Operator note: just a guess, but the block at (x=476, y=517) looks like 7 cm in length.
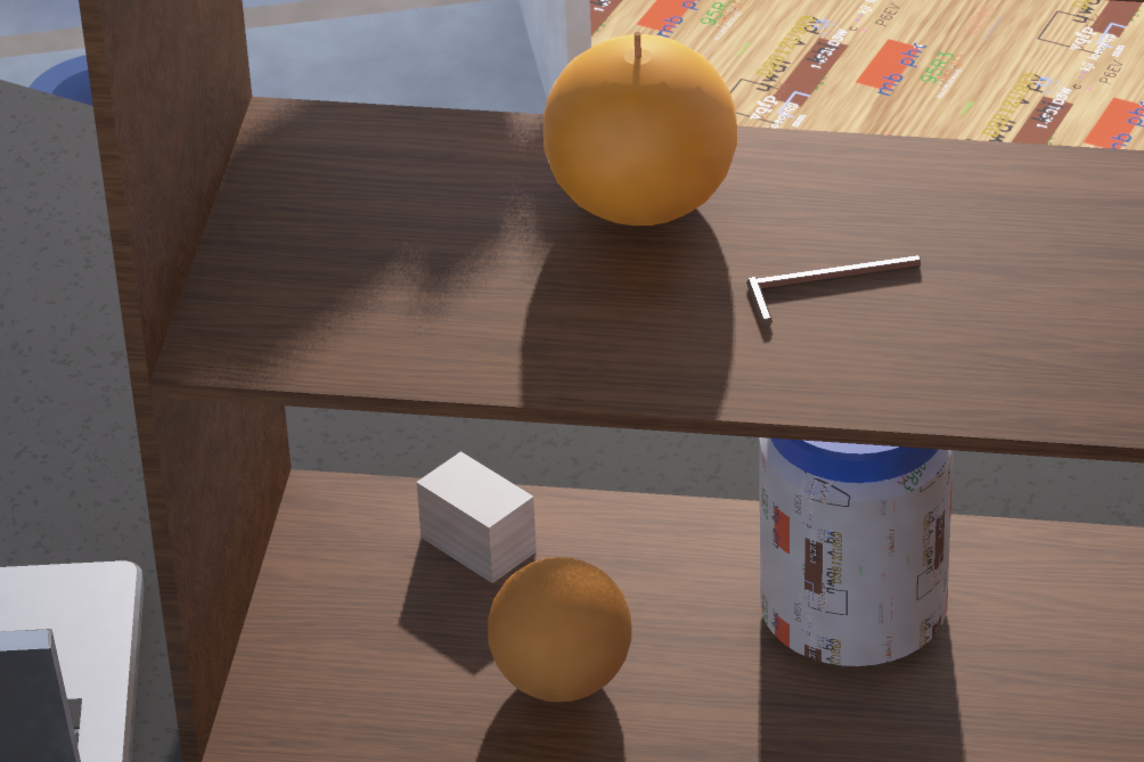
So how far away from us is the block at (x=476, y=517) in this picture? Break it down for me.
Real size ≈ 5.5 cm
Edges: (420, 480), (533, 552)
Size in the image = √((533 − 420)² + (552 − 480)²) = 134 px
Focal length ≈ 3850 px
Depth = focal length × real size ÷ size in the image = 3850 × 5.5 ÷ 134 = 158.0 cm
